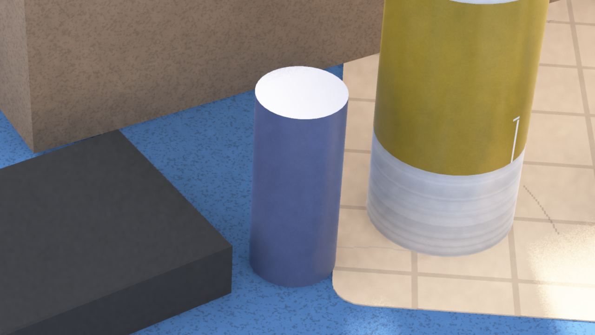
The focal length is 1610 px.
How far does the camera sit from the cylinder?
579 millimeters
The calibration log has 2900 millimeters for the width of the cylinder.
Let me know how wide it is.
2900 millimeters can't be right. It looks like about 33 millimeters.
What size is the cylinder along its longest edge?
85 millimeters
